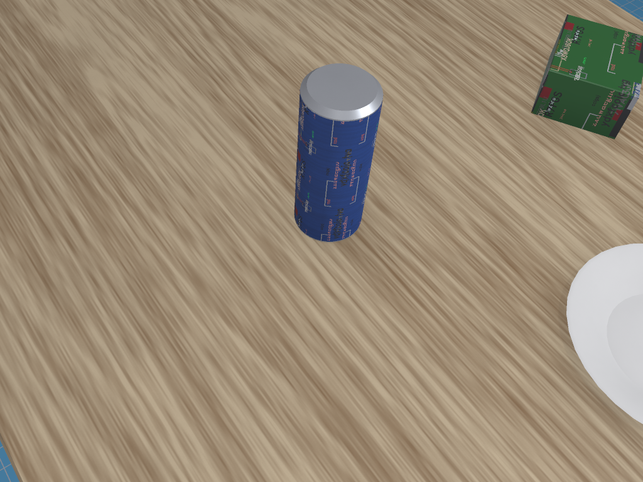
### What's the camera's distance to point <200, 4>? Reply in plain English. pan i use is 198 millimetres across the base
The depth of point <200, 4> is 680 millimetres.

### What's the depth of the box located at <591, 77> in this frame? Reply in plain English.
The depth of the box located at <591, 77> is 568 millimetres.

